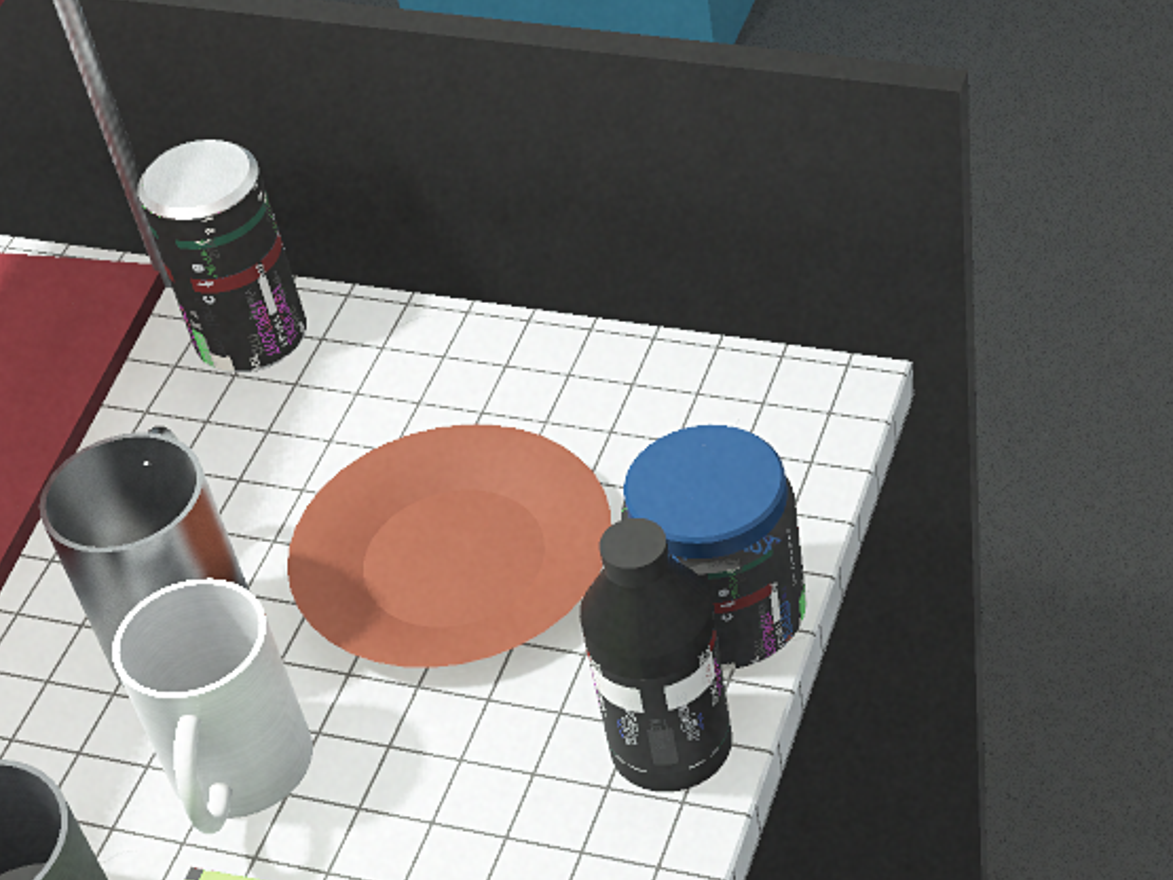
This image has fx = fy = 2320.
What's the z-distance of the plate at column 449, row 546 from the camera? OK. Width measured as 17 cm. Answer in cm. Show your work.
Real size ≈ 17.0 cm (given)
Edge pixels: (289, 585), (607, 506)
Apparent size = √((607 − 289)² + (585 − 506)²) = 328 px
Distance from the camera = focal length × real size ÷ apparent size = 2320 × 17.0 ÷ 328 = 120.2 cm
